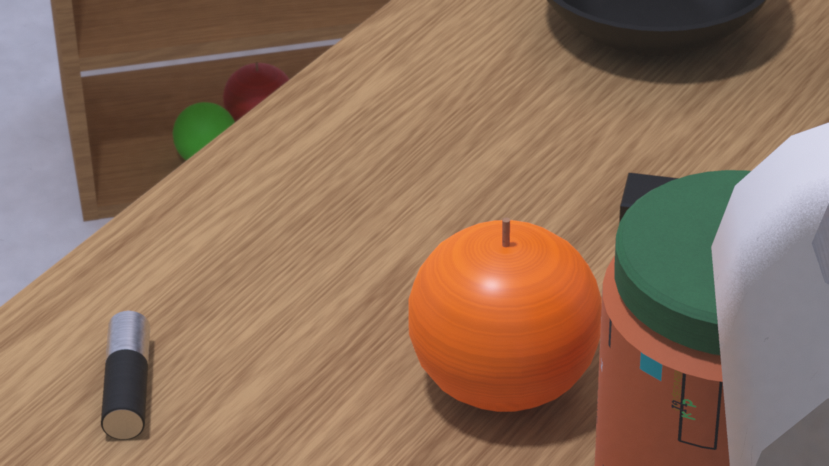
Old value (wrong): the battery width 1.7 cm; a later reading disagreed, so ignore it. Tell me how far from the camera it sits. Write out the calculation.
Actual size ≈ 1.4 cm
Edges: (104, 374), (146, 376)
Apparent size = √((146 - 104)² + (376 - 374)²) = 42 px
Focal length ≈ 2310 px
Depth = focal length × actual size / apparent size = 2310 × 1.4 / 42 = 77.0 cm
